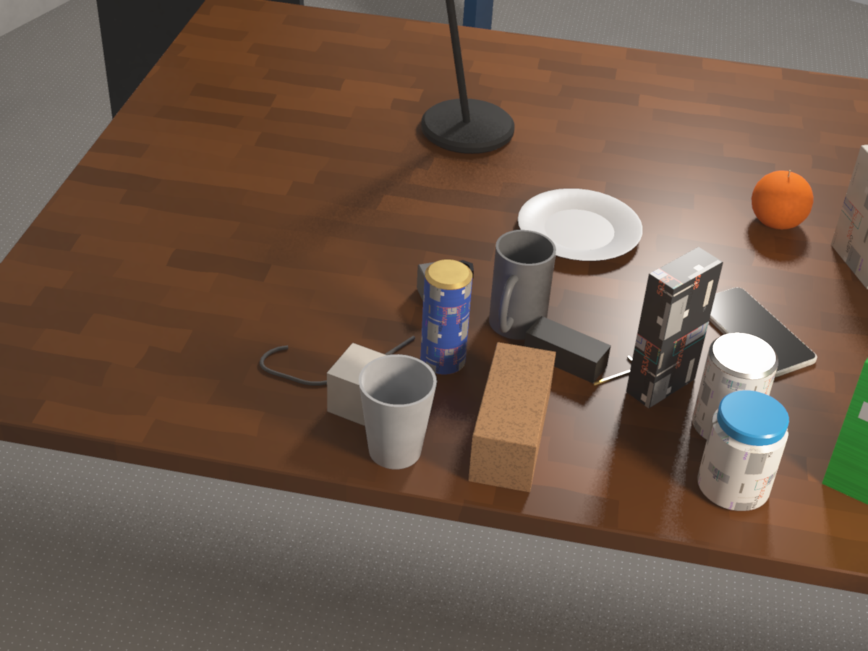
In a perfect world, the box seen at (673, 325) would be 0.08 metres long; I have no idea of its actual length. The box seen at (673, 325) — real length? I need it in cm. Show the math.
Distance ≈ 139.7 cm
Endpoints: (653, 405), (690, 251)
Size in the image = √((690 − 653)² + (405 − 251)²) = 158 px
Focal length ≈ 1250 px
Physical size = distance × size in the image ÷ focal length = 139.7 × 158 ÷ 1250 = 17.7 cm
